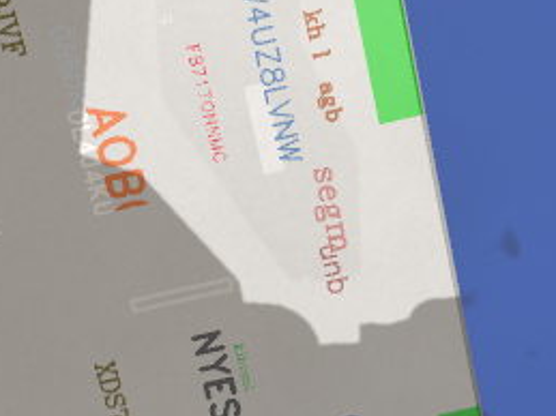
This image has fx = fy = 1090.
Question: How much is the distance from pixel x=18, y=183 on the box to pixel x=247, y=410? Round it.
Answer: 5 cm

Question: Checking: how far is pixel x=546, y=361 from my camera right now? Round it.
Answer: 21 cm

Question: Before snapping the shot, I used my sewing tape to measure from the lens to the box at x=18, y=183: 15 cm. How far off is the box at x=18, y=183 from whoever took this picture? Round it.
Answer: 15 cm

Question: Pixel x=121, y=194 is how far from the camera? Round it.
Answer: 15 cm

